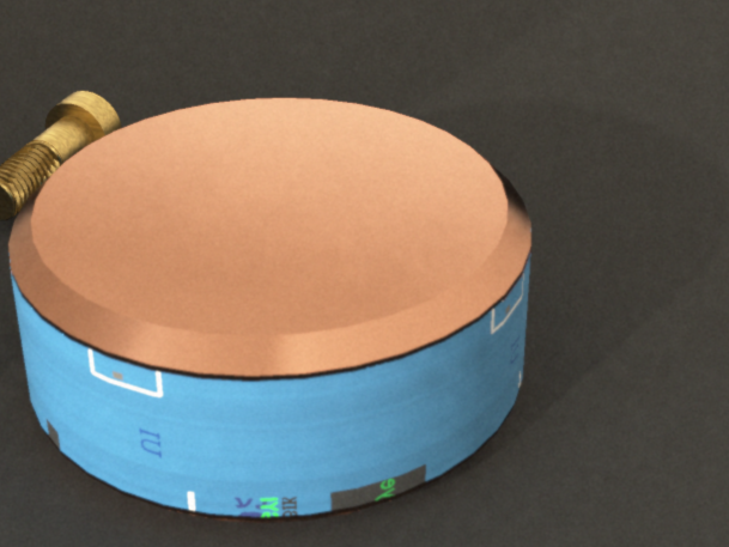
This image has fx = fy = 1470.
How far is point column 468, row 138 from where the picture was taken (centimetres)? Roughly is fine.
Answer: The depth of point column 468, row 138 is 33 centimeters.
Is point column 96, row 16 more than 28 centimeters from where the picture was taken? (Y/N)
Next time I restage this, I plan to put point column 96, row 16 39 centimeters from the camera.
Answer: Y
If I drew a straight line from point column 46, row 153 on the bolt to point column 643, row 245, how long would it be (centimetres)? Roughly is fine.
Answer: Measured point to point, point column 46, row 153 on the bolt and point column 643, row 245 are 12 centimeters apart.
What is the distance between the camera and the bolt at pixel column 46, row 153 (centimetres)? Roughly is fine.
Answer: The z-distance from the camera to the bolt at pixel column 46, row 153 is 30 centimeters.
